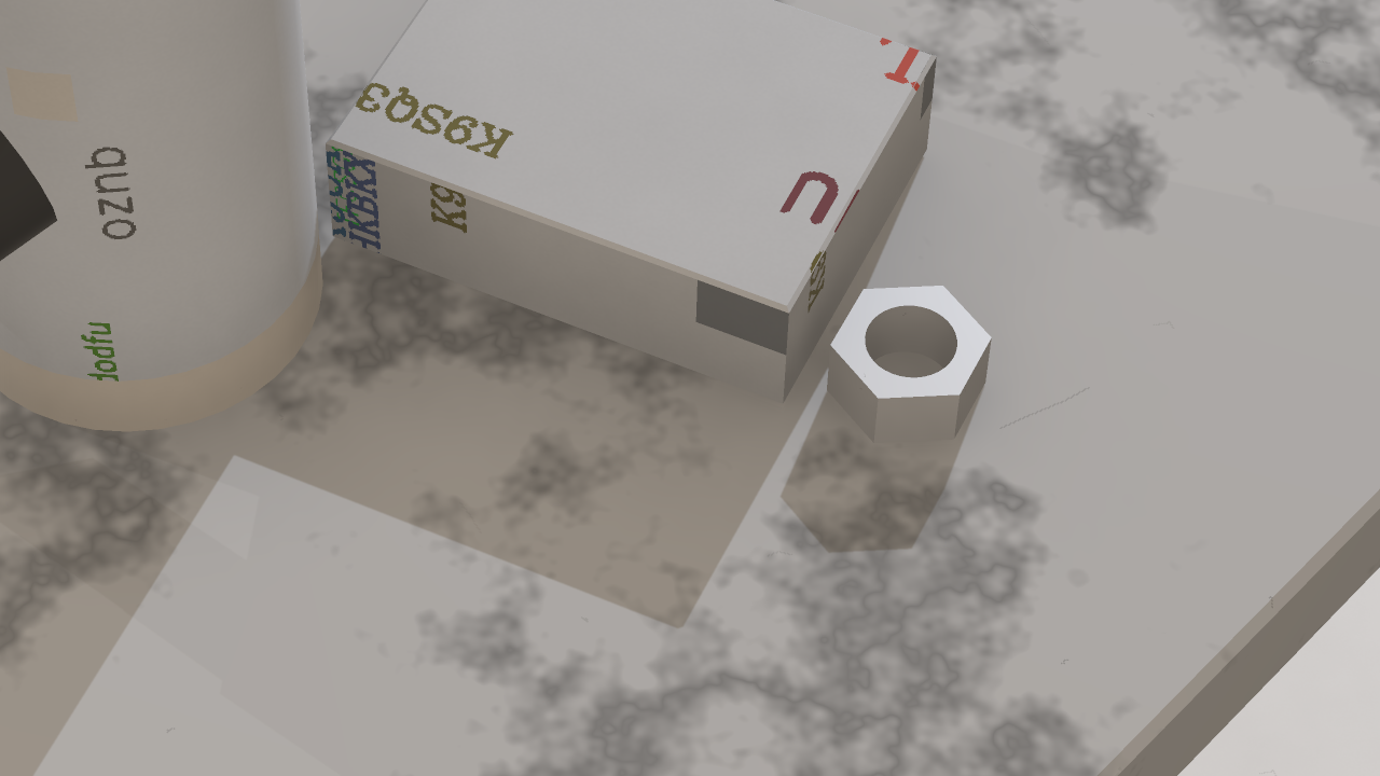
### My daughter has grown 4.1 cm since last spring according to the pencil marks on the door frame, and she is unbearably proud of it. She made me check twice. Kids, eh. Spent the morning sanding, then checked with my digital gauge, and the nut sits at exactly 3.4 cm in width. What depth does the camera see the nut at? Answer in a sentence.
The camera is 83.6 cm from the nut.

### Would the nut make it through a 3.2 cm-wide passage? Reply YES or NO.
NO

